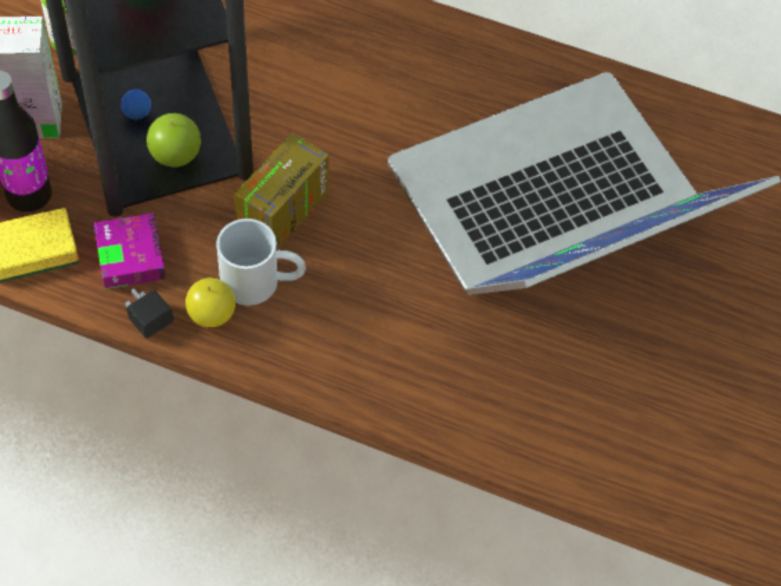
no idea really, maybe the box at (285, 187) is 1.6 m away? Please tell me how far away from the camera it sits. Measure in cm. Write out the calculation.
True span ≈ 12.4 cm
Endpoints: (257, 219), (320, 150)
Span in the image = √((320 − 257)² + (219 − 150)²) = 93 px
Focal length ≈ 1610 px
Distance = focal length × true span / span in the image = 1610 × 12.4 / 93 = 214.7 cm
